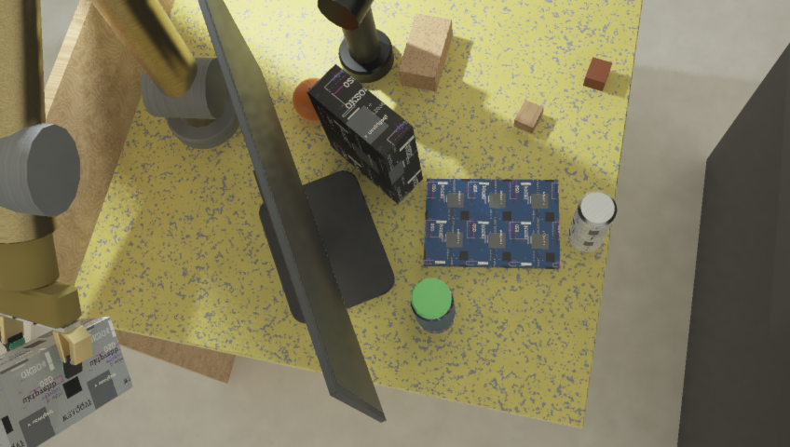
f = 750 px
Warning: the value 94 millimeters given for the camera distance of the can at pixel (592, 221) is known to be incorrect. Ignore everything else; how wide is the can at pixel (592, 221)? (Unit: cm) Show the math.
Distance from the camera ≈ 102.9 cm
Opposite edges: (575, 213), (607, 229)
Apparent size = √((607 - 575)² + (229 - 213)²) = 36 px
Actual size = distance from the camera × apparent size / focal length = 102.9 × 36 / 750 = 4.9 cm
